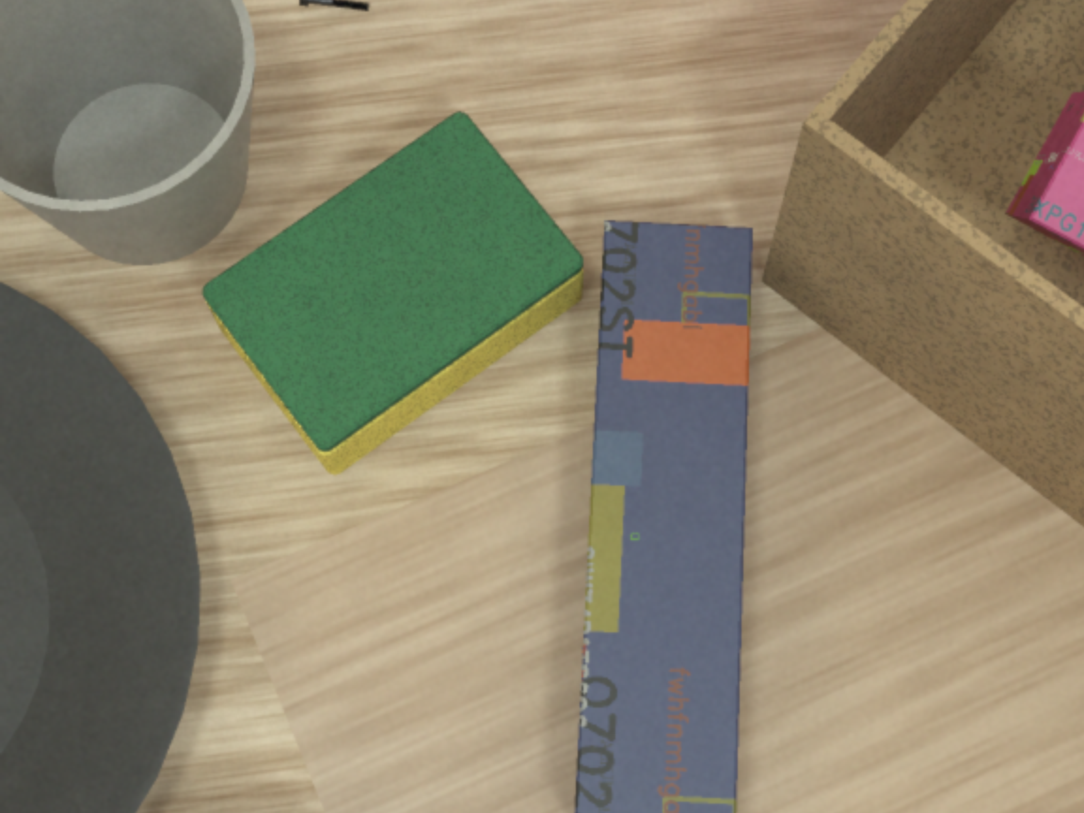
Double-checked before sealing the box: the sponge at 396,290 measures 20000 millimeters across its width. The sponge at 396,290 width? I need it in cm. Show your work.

20000 millimeters can't be right, so I'll go by the picture.
Distance from the camera ≈ 62.5 cm
Endpoints: (333, 198), (466, 383)
Span in the image = √((466 - 333)² + (383 - 198)²) = 228 px
Focal length ≈ 2090 px
Actual span = distance from the camera · span in the image / focal length = 62.5 · 228 / 2090 = 6.8 cm
